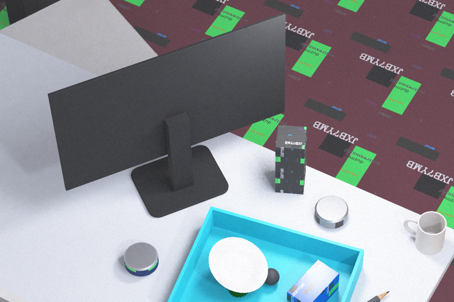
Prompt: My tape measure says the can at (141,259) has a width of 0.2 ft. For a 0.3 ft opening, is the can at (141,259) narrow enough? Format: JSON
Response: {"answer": true}

